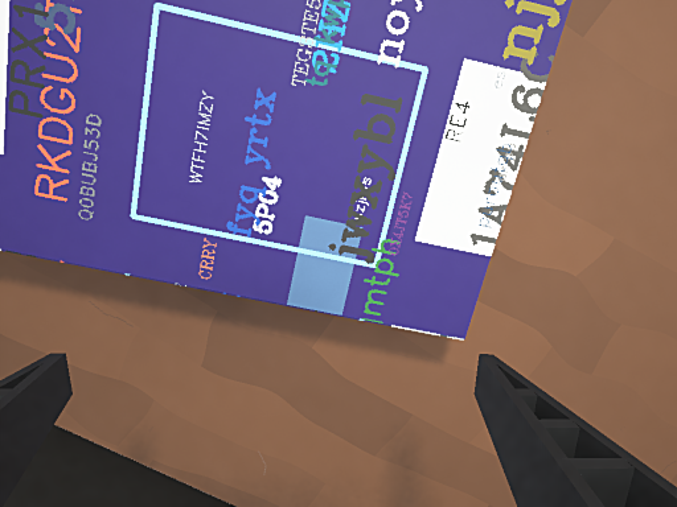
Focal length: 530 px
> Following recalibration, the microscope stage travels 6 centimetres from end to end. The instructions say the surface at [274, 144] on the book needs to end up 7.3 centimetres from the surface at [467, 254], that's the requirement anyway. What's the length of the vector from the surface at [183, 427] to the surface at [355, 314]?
In the real scene, the surface at [183, 427] and the surface at [355, 314] are separated by 10.3 centimetres, point to point.
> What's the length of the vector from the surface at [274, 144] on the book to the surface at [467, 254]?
The surface at [274, 144] on the book and the surface at [467, 254] are 7.7 centimetres apart.
